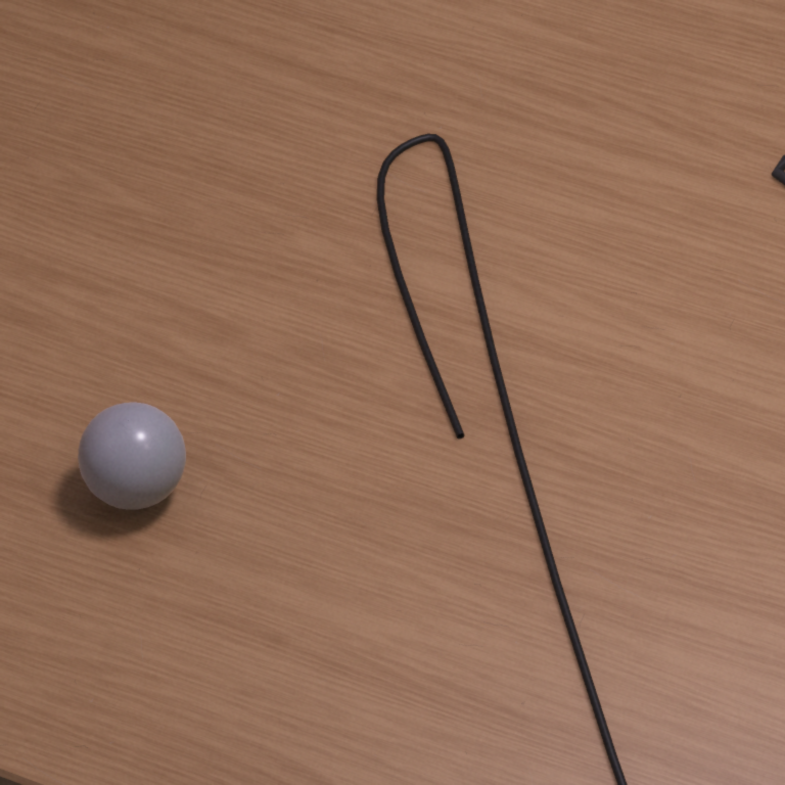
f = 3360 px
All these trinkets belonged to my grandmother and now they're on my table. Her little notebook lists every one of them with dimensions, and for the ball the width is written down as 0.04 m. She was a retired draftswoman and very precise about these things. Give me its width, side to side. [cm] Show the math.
Real size ≈ 4.0 cm (from the question)
Answer: 4.0 cm
